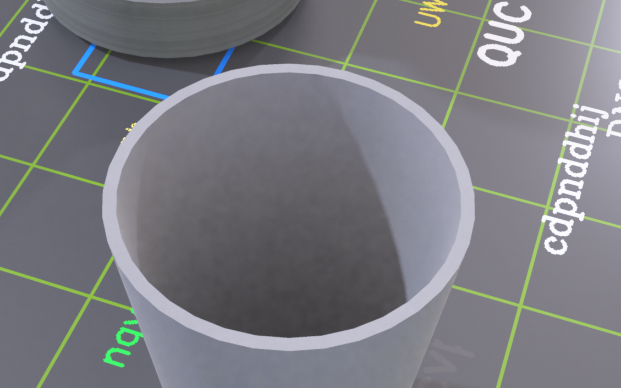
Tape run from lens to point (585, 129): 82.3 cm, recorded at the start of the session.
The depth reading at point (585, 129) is 82.3 cm.
